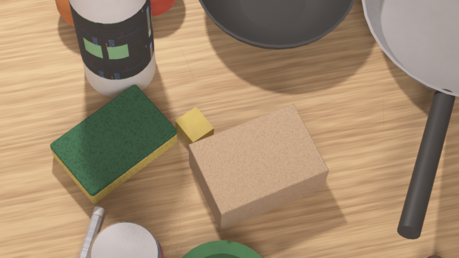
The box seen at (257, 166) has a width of 12cm.
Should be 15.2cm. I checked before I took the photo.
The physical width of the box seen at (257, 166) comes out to 15.2cm.
